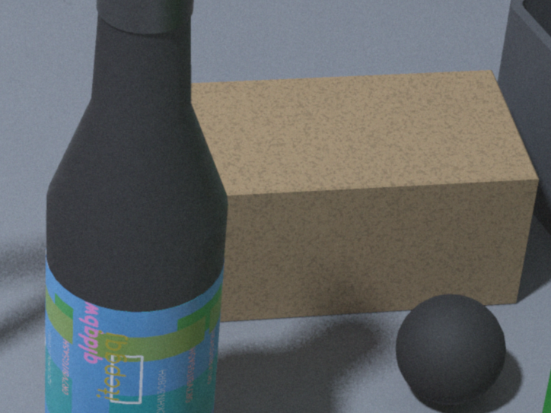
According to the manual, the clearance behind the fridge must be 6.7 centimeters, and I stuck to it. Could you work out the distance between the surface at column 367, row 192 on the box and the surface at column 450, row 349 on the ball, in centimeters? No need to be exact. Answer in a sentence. A straight line from the surface at column 367, row 192 on the box to the surface at column 450, row 349 on the ball would be 7 centimeters long.
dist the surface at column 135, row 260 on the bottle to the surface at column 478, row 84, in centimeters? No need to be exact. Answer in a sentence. As the crow flies, the surface at column 135, row 260 on the bottle to the surface at column 478, row 84 is 26 centimeters.
